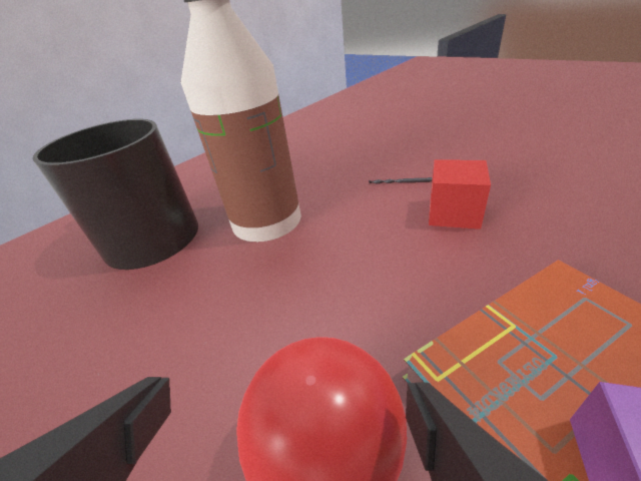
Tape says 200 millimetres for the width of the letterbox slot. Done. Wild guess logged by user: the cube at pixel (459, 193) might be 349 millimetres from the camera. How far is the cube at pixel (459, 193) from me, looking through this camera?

255 millimetres

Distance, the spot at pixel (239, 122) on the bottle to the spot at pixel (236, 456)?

196 millimetres

